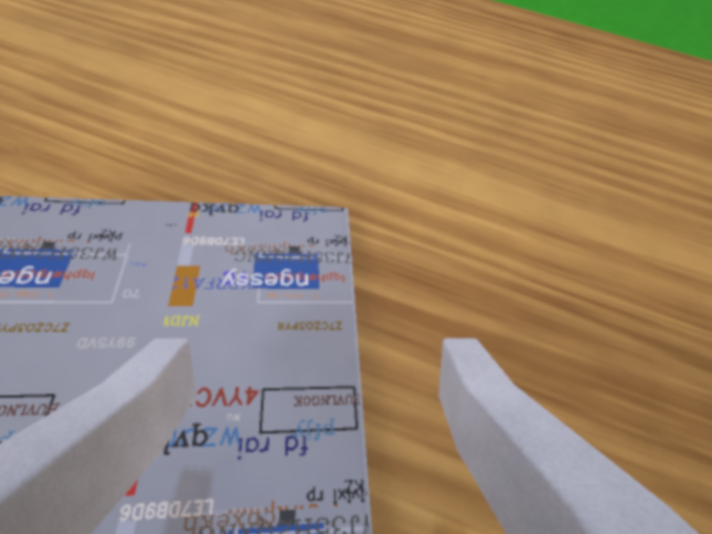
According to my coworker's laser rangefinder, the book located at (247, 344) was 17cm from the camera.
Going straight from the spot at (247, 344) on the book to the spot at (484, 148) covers 22.2cm.
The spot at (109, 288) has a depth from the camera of 17.7cm.
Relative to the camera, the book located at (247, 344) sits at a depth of 17cm.
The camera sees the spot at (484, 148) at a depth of 28.8cm.
